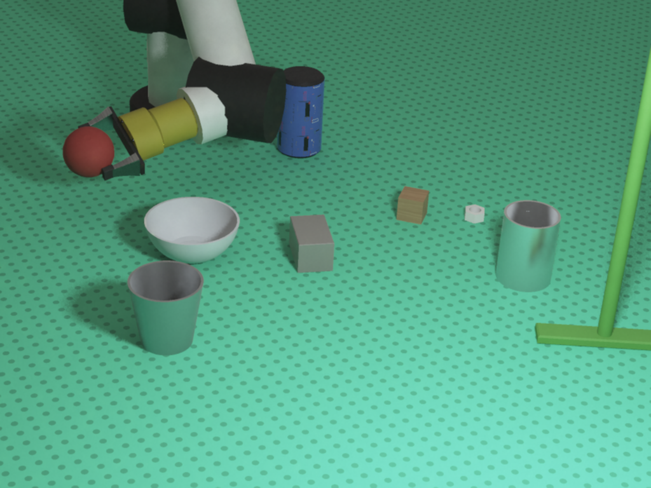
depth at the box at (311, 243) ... 1.64 m
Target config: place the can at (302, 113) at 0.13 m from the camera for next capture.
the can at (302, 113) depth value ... 1.88 m
